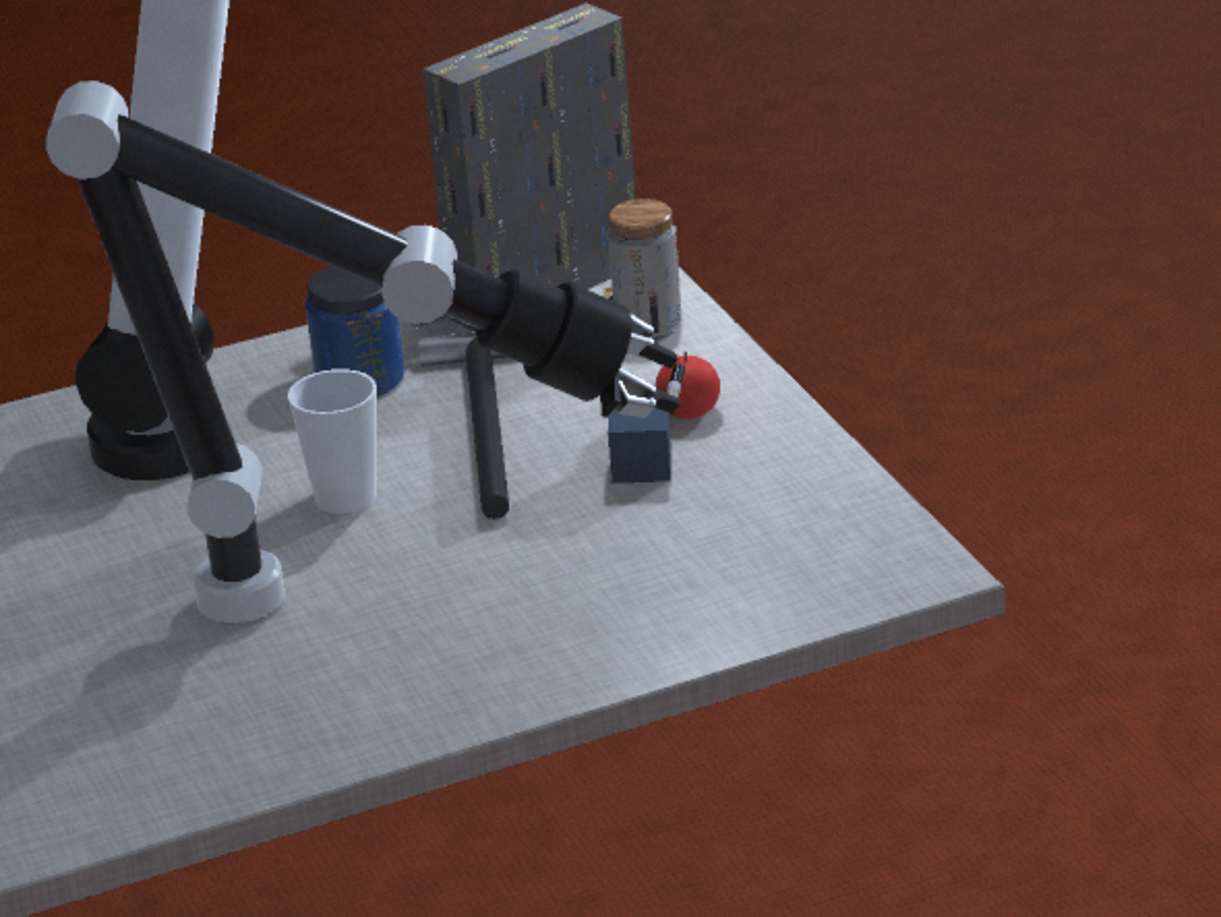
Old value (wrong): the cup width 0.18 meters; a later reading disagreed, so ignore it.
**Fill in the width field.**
Edge to edge, the cup spans 0.07 meters.

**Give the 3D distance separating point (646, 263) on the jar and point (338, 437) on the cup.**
Straight-line distance, point (646, 263) on the jar to point (338, 437) on the cup: 0.4 meters.

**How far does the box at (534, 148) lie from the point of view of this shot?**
Measured from the camera, the box at (534, 148) is 3.43 meters away.

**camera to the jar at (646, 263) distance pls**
The camera is separated from the jar at (646, 263) by 3.39 meters.

